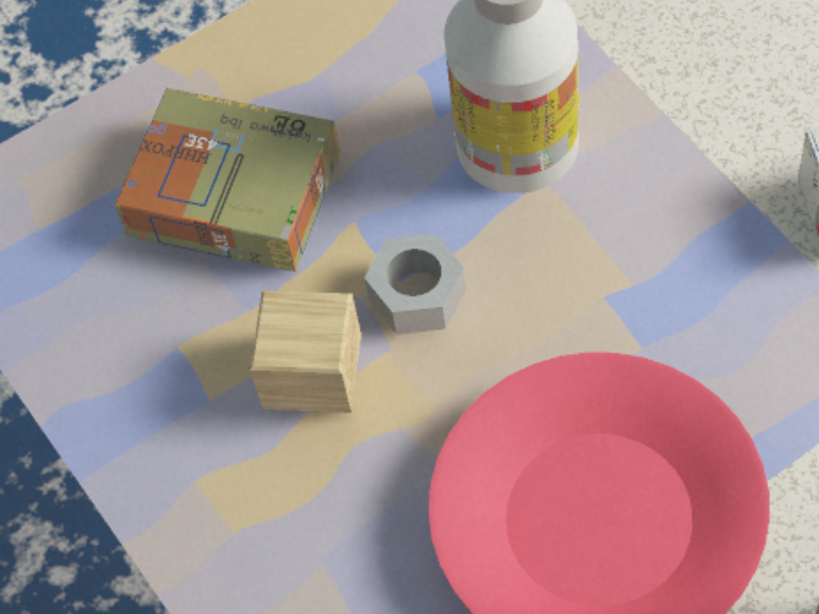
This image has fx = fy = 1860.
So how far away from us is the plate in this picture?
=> Roughly 78.9 centimeters.
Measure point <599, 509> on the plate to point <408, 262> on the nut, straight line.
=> roughly 14.7 centimeters
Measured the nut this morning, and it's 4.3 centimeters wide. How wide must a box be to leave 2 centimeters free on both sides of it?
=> It works out to 8.3 centimeters.
